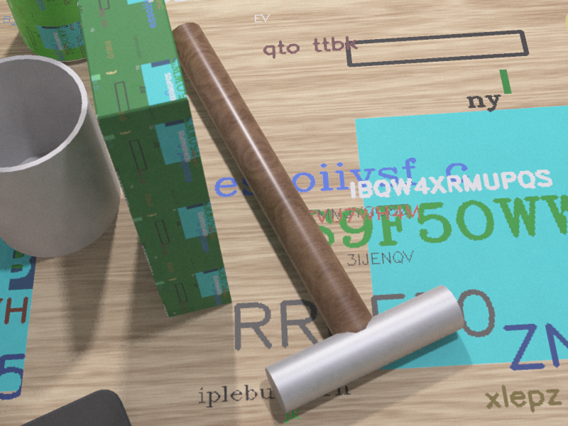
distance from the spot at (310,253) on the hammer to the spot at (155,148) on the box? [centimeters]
Approx. 15.3cm.
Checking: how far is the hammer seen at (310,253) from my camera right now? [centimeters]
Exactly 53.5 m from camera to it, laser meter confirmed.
I think there's been a mix-up: it looks like 53.5cm, not 53.5 m.
